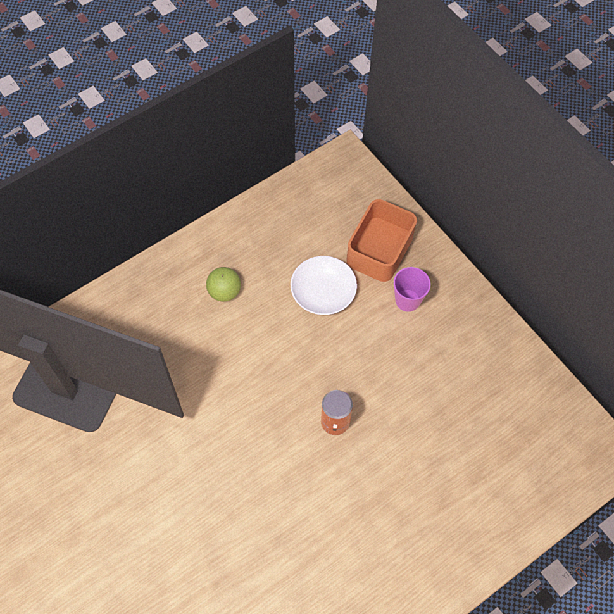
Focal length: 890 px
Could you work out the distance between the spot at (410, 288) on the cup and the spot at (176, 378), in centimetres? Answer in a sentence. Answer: I get 60 centimeters.
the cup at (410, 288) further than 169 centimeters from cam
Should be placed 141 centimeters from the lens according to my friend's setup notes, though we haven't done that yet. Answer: Yes.
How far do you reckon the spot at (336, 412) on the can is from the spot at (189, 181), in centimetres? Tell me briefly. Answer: Close to 101 centimeters.
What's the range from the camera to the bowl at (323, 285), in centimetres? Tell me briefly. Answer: About 217 centimeters from the camera.
